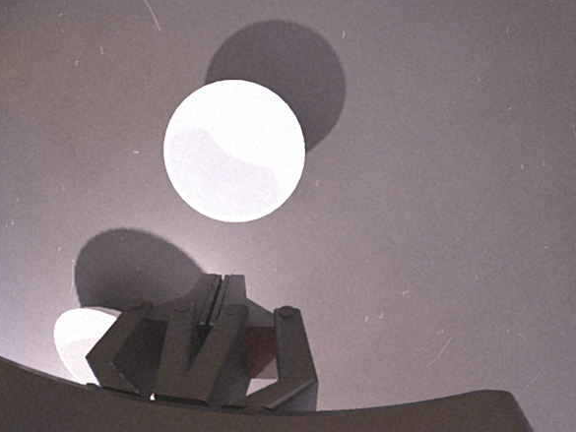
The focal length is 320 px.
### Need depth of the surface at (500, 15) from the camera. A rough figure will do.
~0.18 m

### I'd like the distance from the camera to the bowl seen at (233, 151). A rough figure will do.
~0.22 m

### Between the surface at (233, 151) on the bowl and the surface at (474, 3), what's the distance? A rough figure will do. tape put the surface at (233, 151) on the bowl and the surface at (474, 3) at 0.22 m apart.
0.22 m

